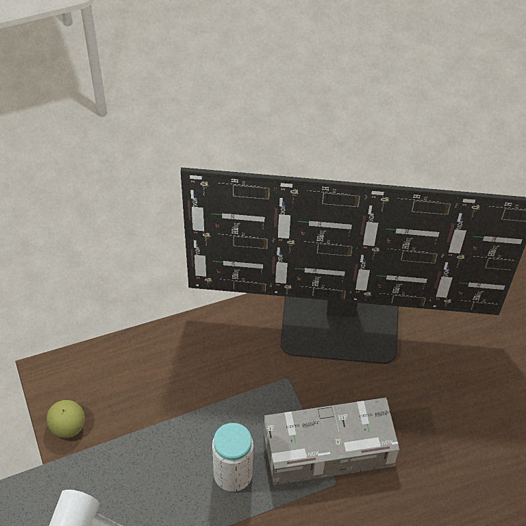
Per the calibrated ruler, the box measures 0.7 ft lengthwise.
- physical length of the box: 0.7 ft
